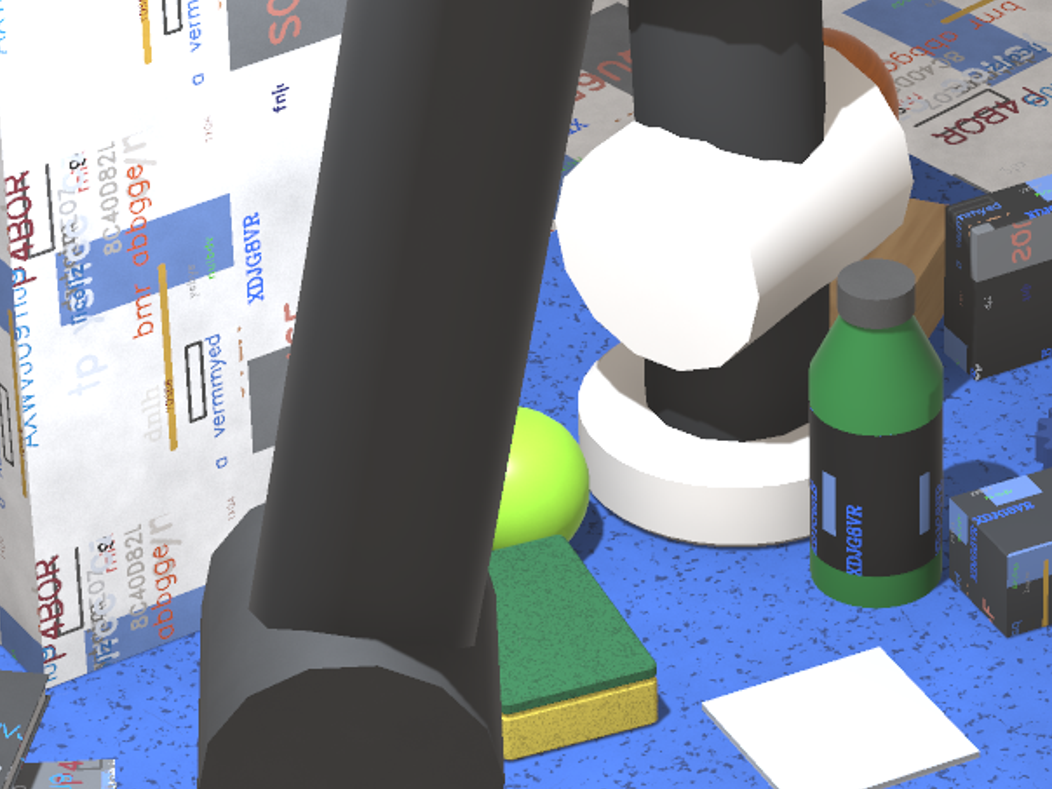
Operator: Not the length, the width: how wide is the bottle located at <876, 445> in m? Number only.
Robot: 0.05
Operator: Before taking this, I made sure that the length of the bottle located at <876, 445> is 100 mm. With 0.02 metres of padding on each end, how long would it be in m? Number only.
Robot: 0.14
